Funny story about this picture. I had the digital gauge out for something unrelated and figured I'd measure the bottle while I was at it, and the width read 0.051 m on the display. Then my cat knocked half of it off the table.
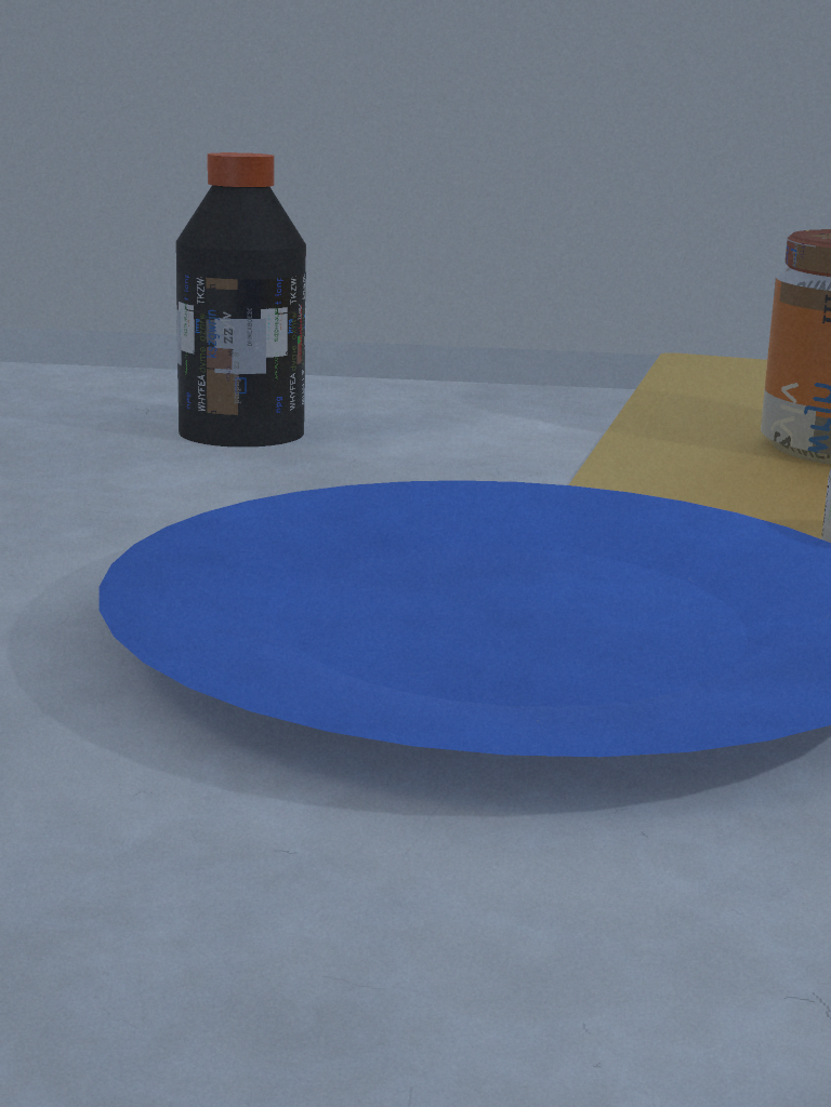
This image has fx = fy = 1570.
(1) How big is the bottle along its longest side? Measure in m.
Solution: 0.114 m
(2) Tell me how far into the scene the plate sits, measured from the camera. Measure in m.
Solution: 0.433 m
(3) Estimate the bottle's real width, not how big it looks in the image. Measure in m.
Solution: 0.051 m
